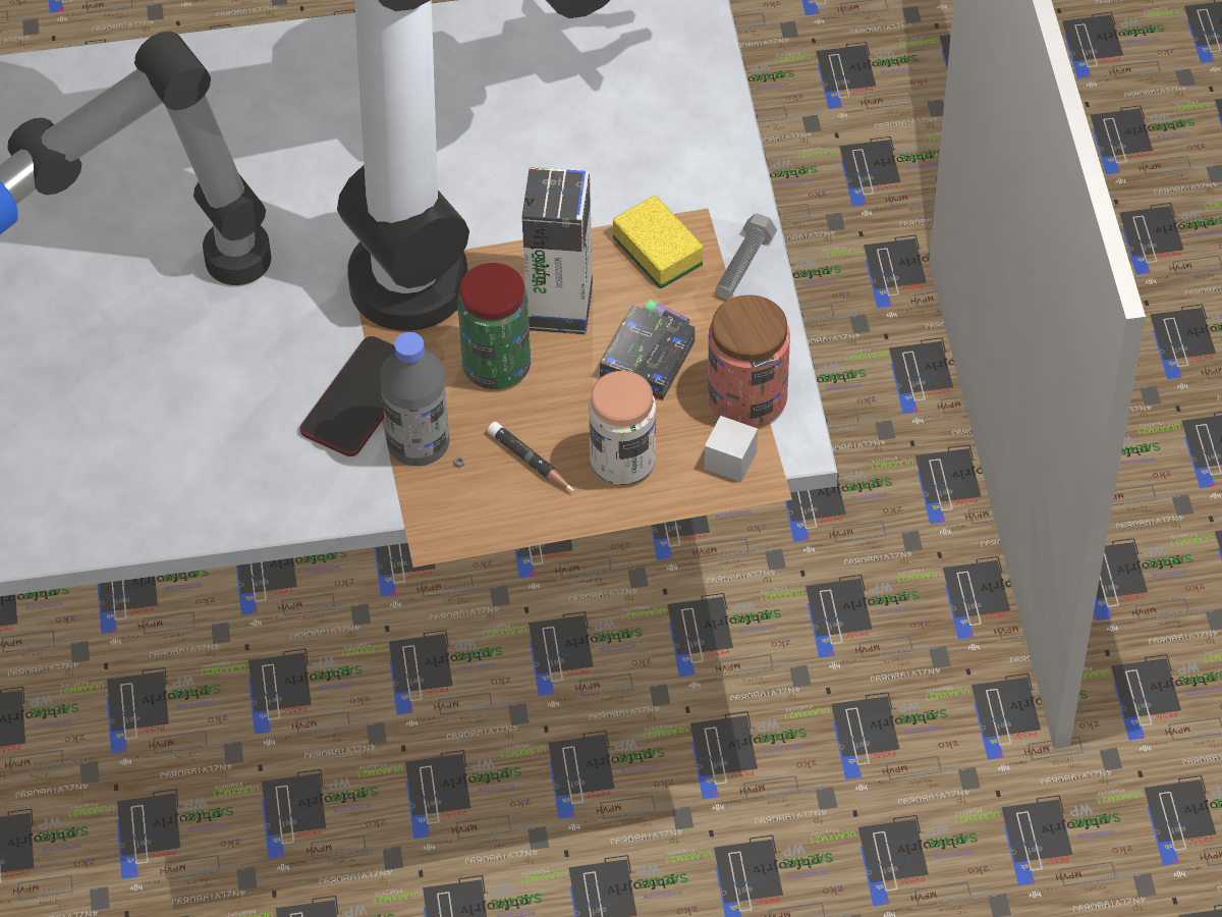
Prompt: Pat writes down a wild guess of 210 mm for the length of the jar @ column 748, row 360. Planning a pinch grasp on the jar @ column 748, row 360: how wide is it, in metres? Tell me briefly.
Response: The width across the jar @ column 748, row 360 works out to 0.08 metres.

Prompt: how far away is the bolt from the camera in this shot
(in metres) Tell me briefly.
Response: The distance from the camera to the bolt is 4 metres.

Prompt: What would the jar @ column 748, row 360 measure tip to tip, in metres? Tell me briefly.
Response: The span of the jar @ column 748, row 360 along its longest direction is 0.14 metres.

